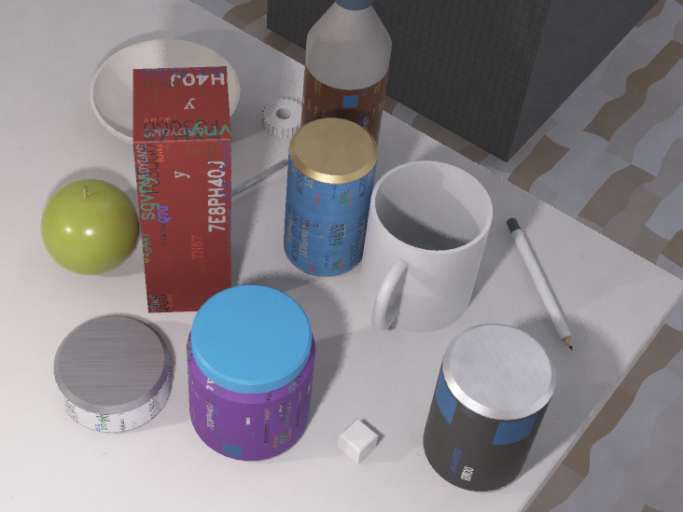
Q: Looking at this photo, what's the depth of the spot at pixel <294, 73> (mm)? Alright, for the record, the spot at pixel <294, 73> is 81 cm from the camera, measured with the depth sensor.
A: 810
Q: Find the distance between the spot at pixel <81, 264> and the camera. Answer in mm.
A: 665
